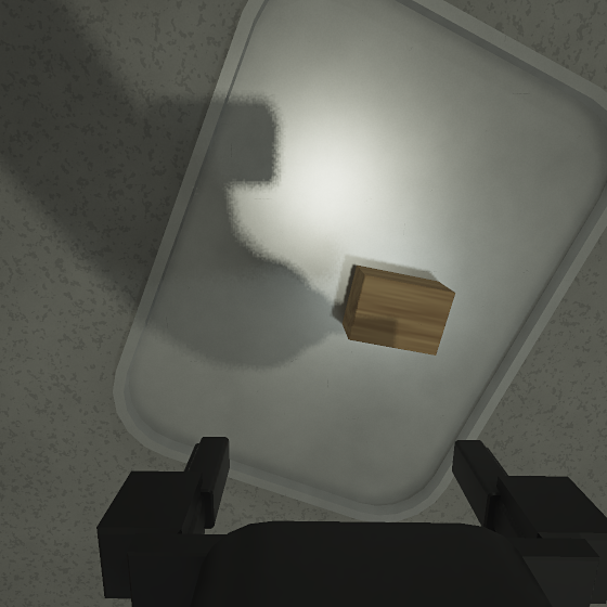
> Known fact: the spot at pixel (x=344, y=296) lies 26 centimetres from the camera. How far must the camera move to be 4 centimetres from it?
22 centimetres
